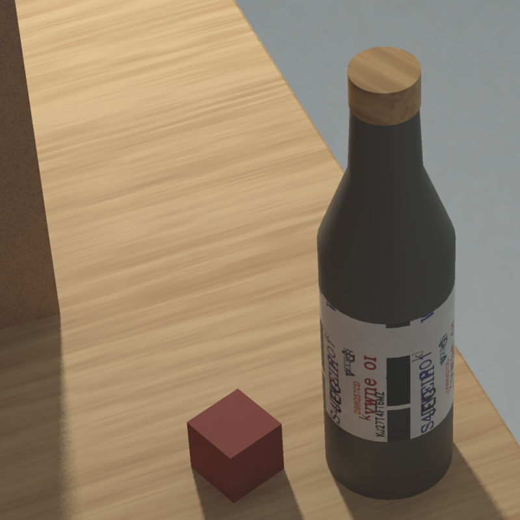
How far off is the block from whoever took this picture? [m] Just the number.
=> 1.099
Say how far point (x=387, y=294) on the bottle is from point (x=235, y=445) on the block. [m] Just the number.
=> 0.124
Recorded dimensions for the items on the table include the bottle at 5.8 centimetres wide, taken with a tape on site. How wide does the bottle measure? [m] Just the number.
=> 0.058
